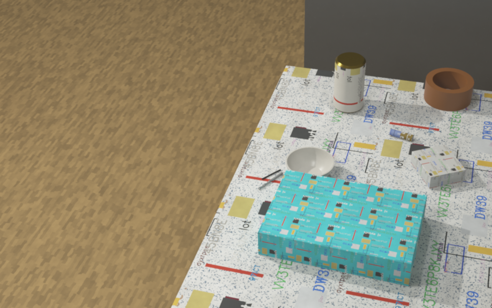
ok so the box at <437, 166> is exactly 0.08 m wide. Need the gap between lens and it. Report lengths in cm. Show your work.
Real size ≈ 8.0 cm (as stated)
Edges: (417, 170), (459, 162)
Apparent size = sqrt((459 - 417)^2 + (170 - 162)^2) = 43 px
Focal length ≈ 790 px
Distance from the camera = focal length * real size / apparent size = 790 * 8.0 / 43 = 147.0 cm
